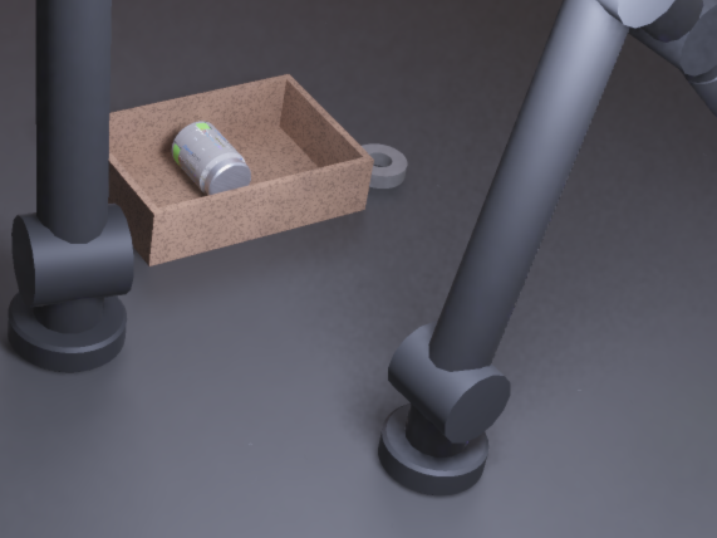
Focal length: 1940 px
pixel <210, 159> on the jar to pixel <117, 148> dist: 0.13 m
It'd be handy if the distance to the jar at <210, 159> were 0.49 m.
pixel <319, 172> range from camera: 2.3 m
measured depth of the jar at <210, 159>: 2.31 m
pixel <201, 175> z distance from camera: 2.31 m
